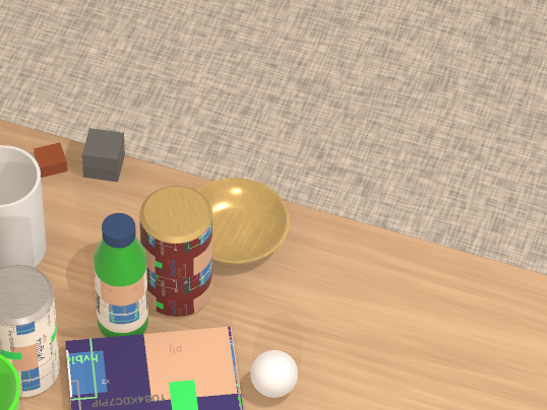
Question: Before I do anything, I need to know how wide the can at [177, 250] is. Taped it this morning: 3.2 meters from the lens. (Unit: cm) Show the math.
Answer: Depth ≈ 320.0 cm (given)
Edge pixels: (145, 251), (211, 251)
Span in pixels = 211 − 145 = 66 px
Focal length ≈ 2510 px
Real span = depth × span in pixels ÷ focal length = 320.0 × 66 ÷ 2510 = 8.4 cm
